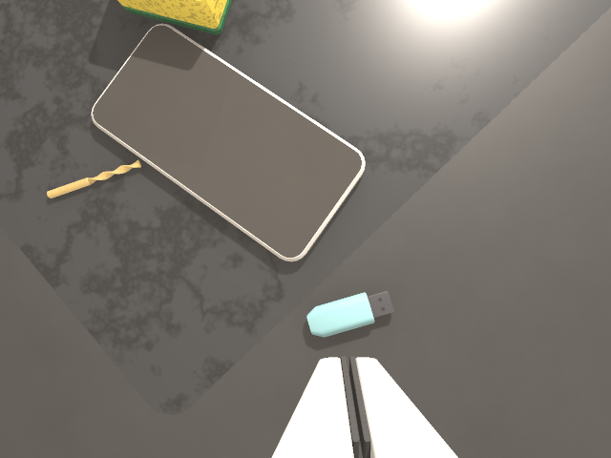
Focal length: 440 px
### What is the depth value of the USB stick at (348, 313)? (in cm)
24.4 centimeters

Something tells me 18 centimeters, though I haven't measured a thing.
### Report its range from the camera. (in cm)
24.4 centimeters

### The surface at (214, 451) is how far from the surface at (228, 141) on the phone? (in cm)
17.8 centimeters

